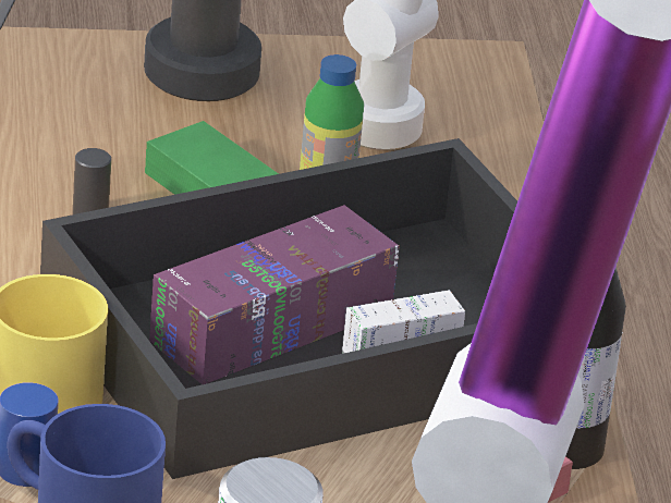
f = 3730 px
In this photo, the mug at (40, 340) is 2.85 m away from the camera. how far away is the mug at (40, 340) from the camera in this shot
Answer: No need to estimate: it's 2.85 m.
